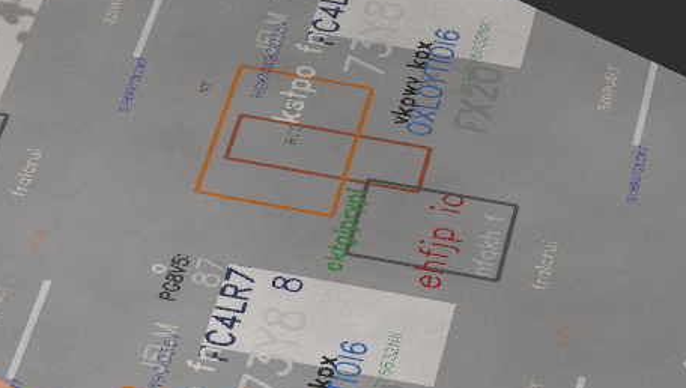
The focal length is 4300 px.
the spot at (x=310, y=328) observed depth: 746 mm
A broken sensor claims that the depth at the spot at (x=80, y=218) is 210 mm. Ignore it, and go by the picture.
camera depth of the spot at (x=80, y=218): 765 mm
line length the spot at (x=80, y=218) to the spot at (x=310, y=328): 49 mm
